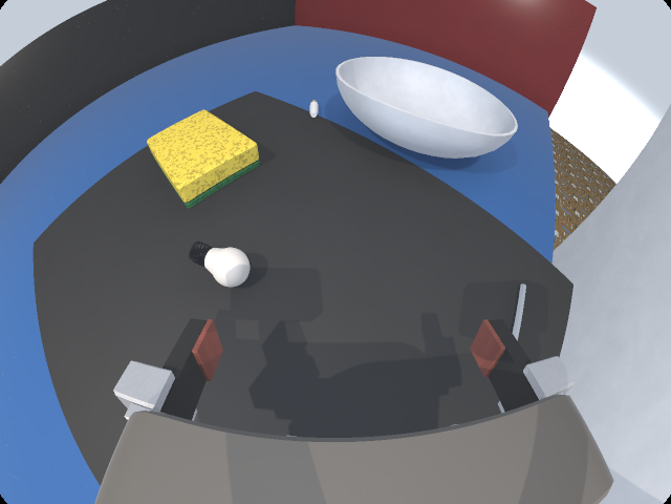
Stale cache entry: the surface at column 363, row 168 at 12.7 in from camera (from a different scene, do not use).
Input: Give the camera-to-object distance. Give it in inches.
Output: 8.5
